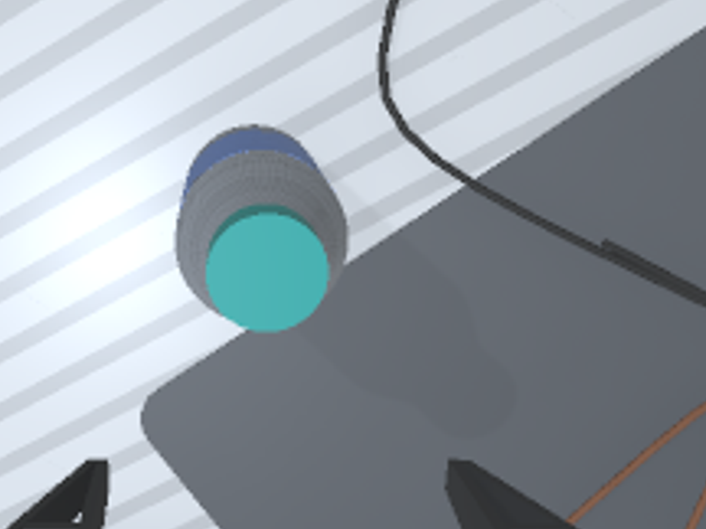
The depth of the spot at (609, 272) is 34.8 cm.
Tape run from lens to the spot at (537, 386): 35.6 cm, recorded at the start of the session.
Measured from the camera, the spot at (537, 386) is 35.6 cm away.
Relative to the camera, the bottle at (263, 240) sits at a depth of 21.8 cm.
